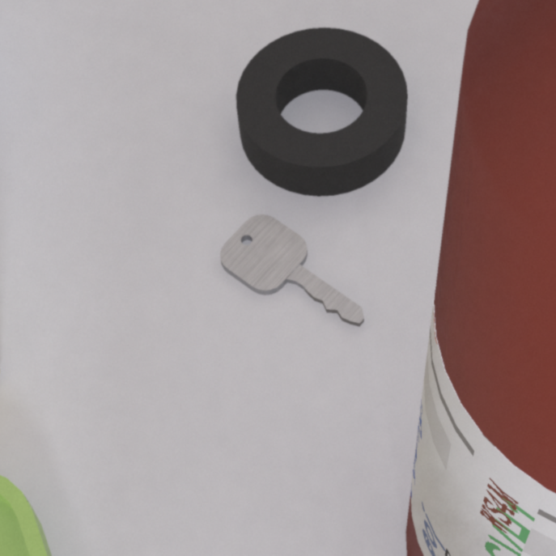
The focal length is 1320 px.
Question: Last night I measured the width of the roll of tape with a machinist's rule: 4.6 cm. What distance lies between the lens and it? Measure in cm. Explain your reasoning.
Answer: Real size = 4.6 cm (as stated)
Opposite edges: (237, 112), (406, 112)
Size in pixels = 406 − 237 = 169 px
Distance = focal length × real size ÷ size in pixels = 1320 × 4.6 ÷ 169 = 35.9 cm
